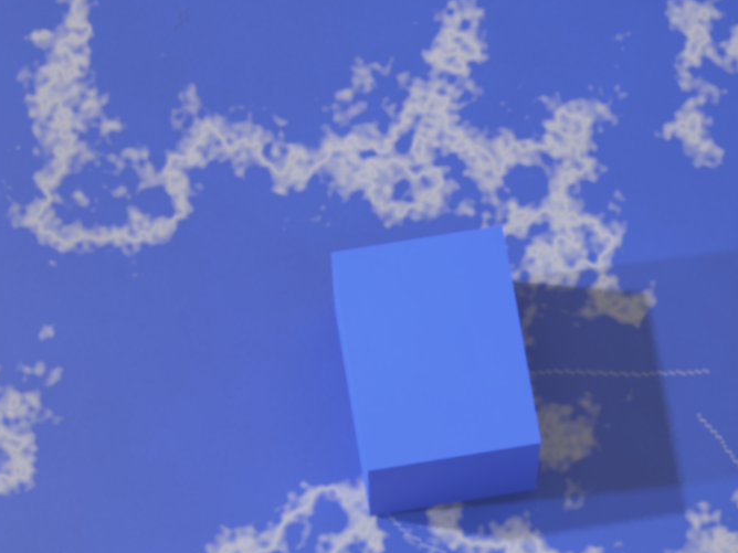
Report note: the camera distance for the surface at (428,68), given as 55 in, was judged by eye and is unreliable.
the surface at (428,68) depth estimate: 41 in
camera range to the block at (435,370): 39 in
